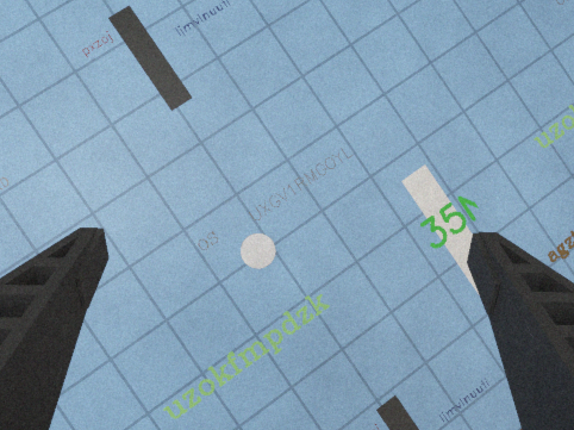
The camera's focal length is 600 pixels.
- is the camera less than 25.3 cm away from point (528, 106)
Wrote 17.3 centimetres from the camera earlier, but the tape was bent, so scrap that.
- no
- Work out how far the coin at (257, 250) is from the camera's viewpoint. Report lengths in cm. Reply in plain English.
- Relative to the camera, the coin at (257, 250) sits at a depth of 31.6 cm.
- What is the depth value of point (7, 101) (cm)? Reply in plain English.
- The range from the camera to point (7, 101) is 30.2 cm.
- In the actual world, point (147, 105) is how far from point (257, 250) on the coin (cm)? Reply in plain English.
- A string stretched from point (257, 250) on the coin to point (147, 105) would measure 9.5 cm.
